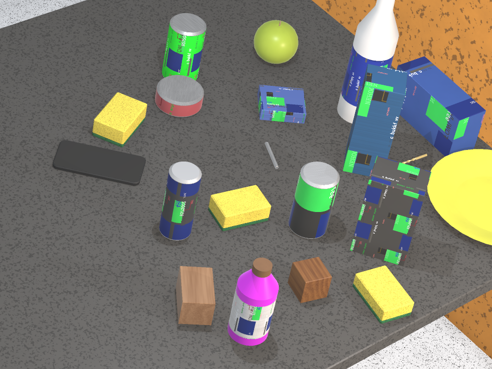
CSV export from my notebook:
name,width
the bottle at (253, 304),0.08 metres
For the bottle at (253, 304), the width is 0.08 metres.
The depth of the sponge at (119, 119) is 3.75 metres.
